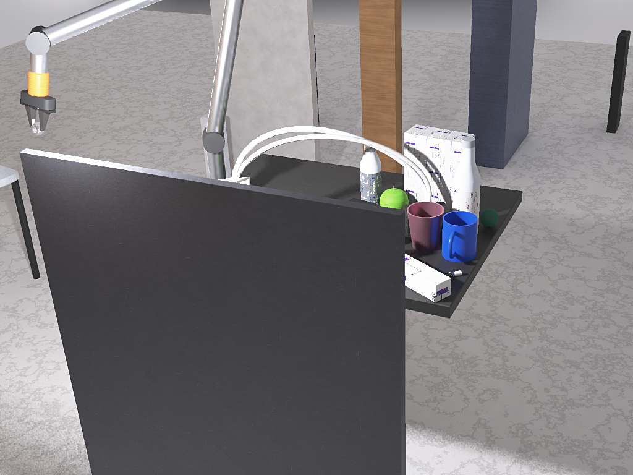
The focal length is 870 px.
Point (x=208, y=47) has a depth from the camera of 6.41 meters.
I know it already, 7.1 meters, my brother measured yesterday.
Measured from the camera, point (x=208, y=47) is 7.1 meters away.
